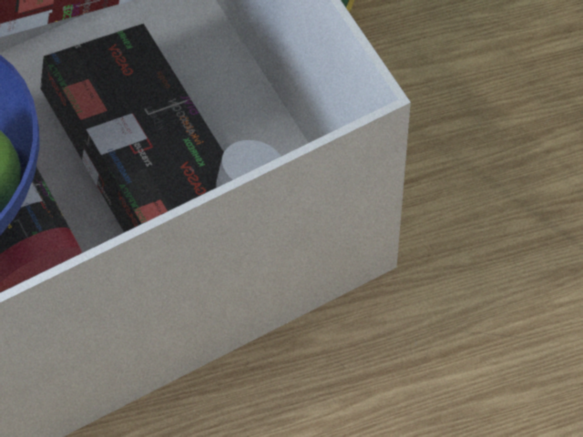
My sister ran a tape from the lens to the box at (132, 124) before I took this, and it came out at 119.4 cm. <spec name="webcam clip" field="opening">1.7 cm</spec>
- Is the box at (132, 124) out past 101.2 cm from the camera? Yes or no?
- Yes.
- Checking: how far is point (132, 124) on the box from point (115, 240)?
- I get 21.9 cm.
